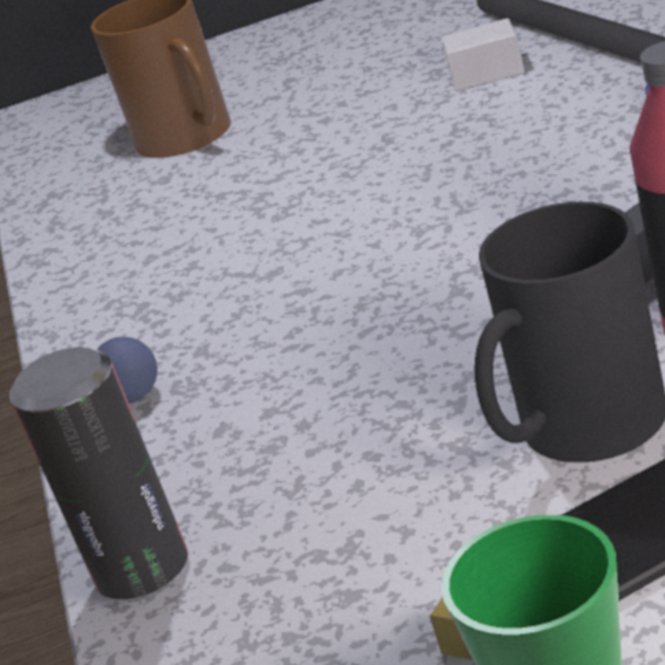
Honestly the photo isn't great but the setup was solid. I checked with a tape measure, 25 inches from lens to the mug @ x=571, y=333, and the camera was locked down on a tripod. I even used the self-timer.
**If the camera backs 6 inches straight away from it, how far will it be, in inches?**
31 inches

